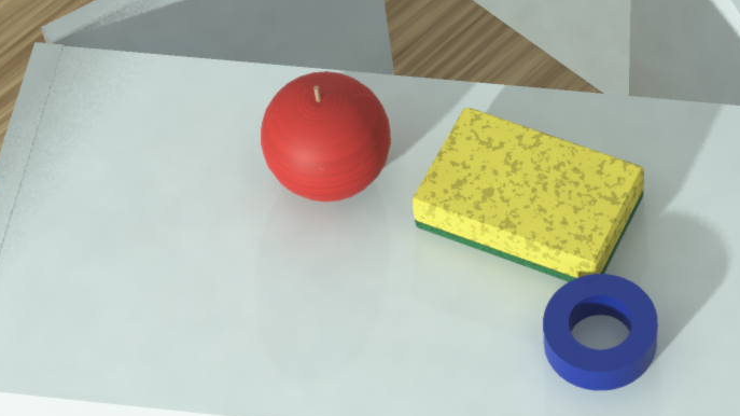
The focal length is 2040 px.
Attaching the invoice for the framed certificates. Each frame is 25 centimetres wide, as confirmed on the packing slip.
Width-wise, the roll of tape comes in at 6 centimetres.
